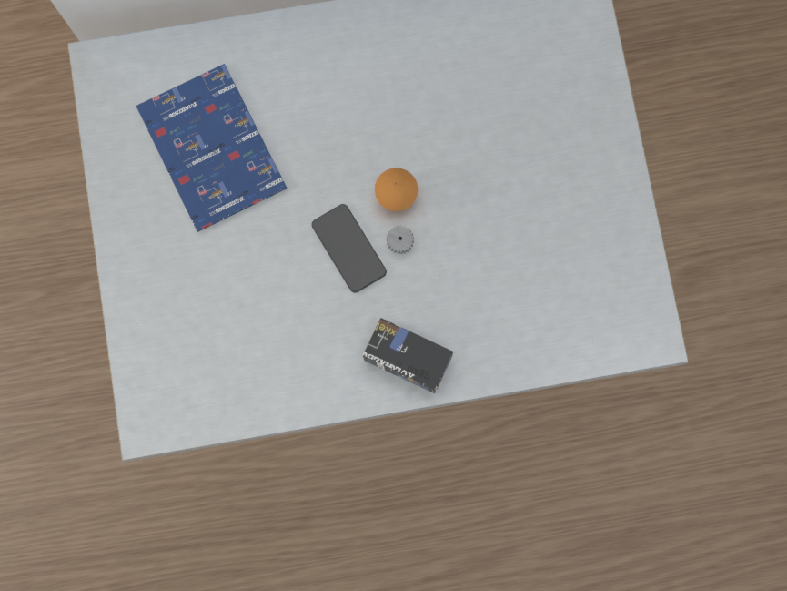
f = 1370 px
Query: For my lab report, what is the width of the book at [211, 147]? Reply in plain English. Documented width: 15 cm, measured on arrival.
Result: The physical width of the book at [211, 147] comes out to 15 cm.
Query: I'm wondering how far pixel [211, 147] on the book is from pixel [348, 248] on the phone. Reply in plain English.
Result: The vector from pixel [348, 248] on the phone to pixel [211, 147] on the book has a length of 26 cm.
